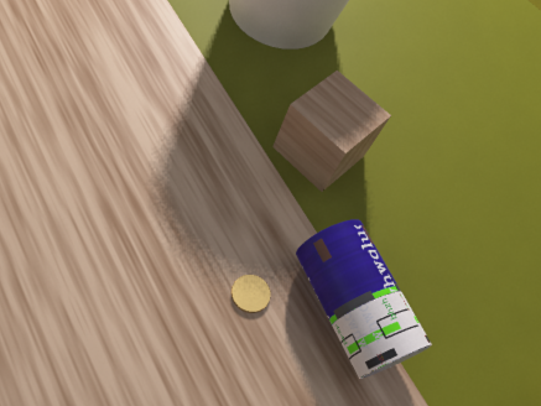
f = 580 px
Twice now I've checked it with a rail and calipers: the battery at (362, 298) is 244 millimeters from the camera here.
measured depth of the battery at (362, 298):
244 millimeters
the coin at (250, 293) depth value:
265 millimeters
